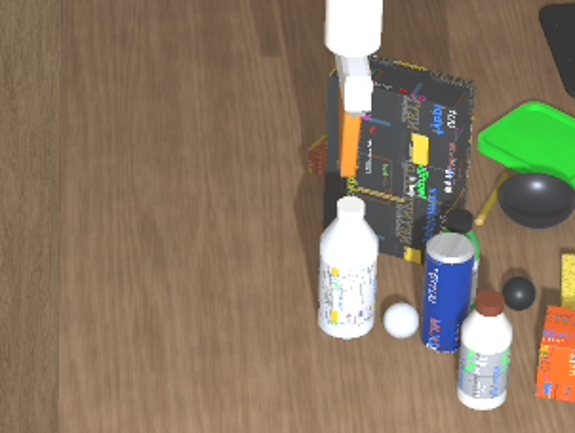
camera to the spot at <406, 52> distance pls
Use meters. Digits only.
3.16
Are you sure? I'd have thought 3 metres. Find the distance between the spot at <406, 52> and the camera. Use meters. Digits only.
3.16
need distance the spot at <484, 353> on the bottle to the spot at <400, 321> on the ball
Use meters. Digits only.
0.14
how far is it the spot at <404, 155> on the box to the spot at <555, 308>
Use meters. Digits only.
0.25
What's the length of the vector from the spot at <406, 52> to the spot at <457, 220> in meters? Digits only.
0.54
